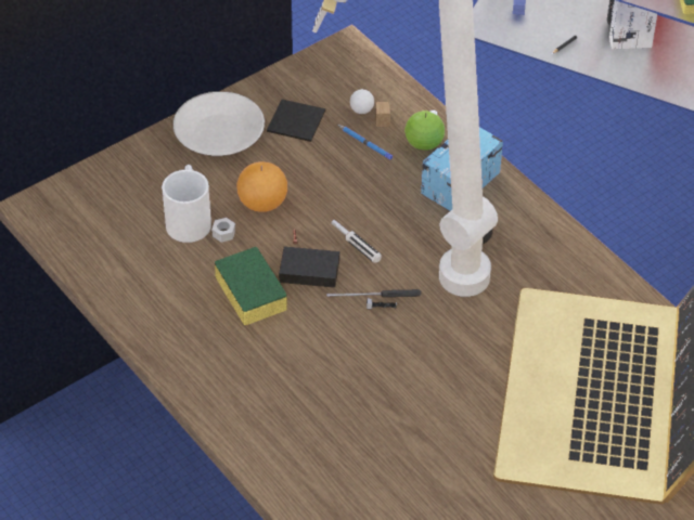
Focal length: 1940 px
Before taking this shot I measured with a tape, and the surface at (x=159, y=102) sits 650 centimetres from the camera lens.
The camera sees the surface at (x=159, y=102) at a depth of 650 centimetres.
